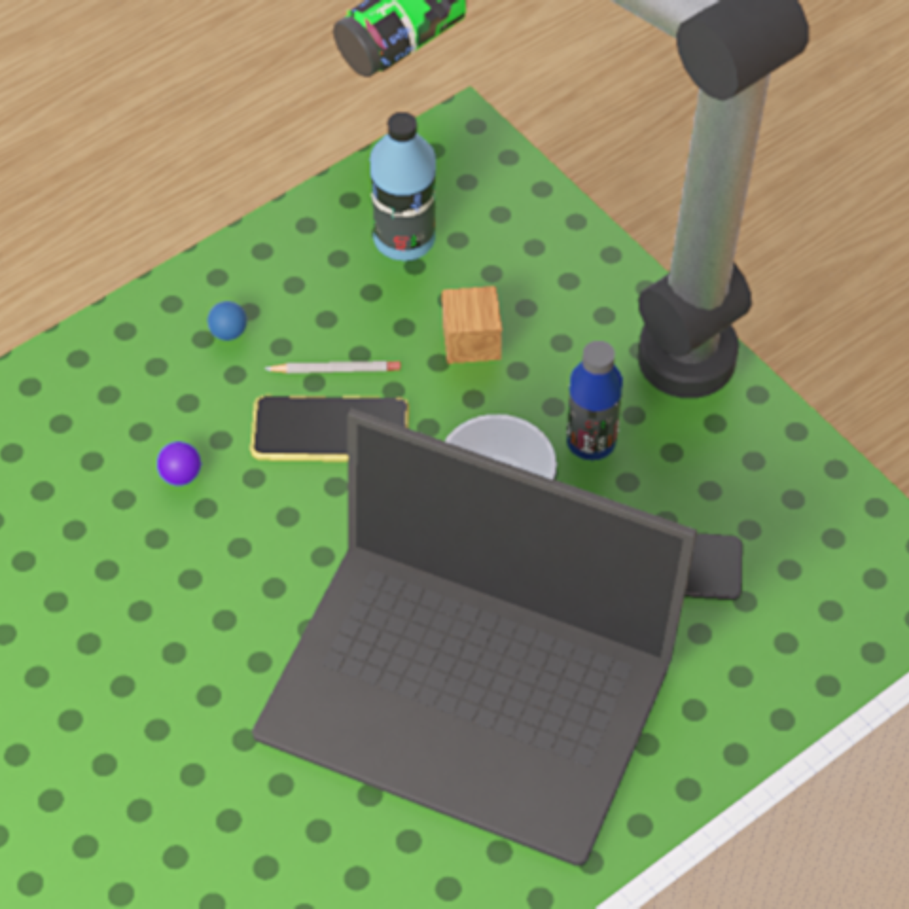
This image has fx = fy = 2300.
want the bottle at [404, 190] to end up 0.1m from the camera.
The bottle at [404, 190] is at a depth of 2.3m.
